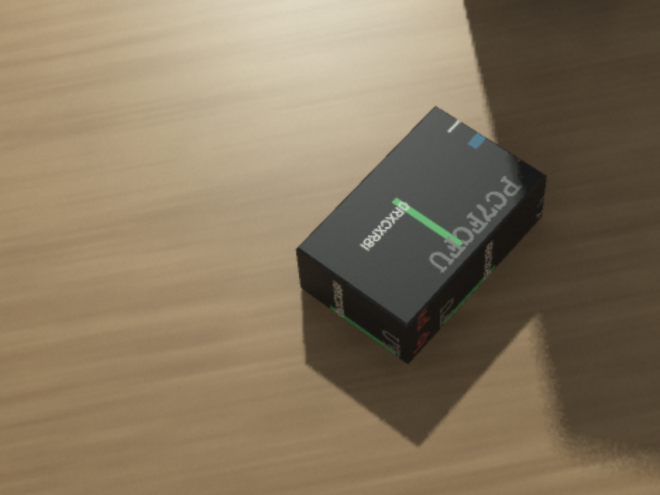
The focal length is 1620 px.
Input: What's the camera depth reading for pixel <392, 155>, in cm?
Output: 53.5 cm
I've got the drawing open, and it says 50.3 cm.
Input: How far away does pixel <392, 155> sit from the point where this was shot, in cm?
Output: 50.3 cm
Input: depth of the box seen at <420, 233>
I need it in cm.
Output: 48.8 cm
